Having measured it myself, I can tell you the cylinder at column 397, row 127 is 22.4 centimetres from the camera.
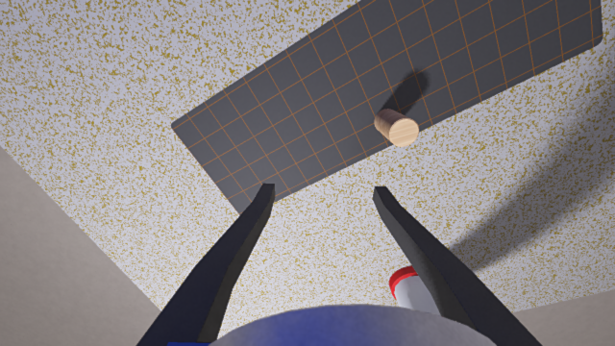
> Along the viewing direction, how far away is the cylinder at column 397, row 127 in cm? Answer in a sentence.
The distance between the lens and the cylinder at column 397, row 127 is 22.4 centimetres.
